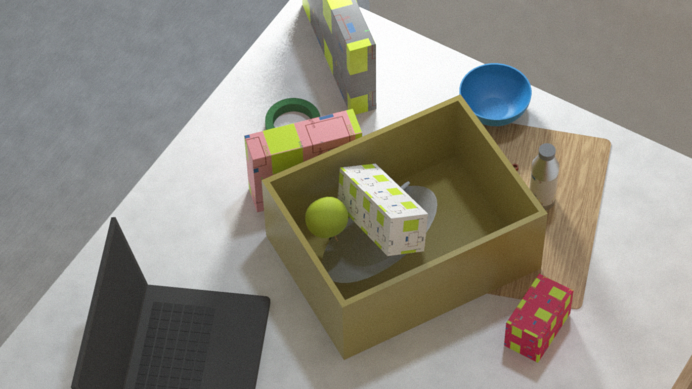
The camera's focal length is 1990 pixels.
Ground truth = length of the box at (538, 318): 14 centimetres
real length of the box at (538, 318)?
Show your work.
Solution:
True size ≈ 14.0 cm (given)
So the length is 14.0 cm.
